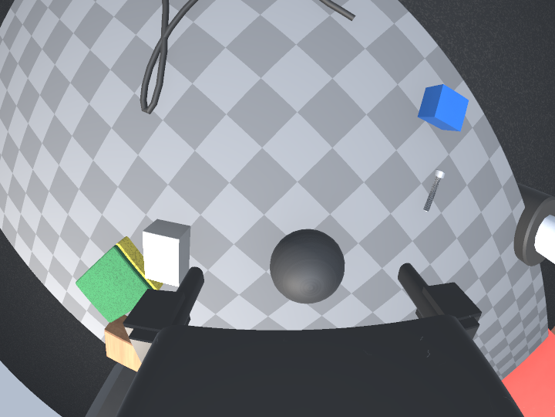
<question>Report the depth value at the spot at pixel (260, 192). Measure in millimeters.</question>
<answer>about 205 millimeters</answer>
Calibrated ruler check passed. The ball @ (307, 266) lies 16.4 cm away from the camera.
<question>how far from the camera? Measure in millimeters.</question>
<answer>164 millimeters</answer>
